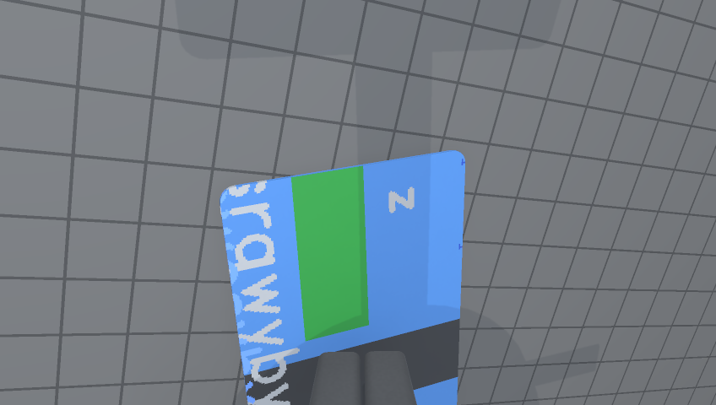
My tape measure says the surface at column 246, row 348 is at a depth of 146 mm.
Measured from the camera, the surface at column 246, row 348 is 146 mm away.
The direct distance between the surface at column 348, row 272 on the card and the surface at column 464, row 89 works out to 54 mm.
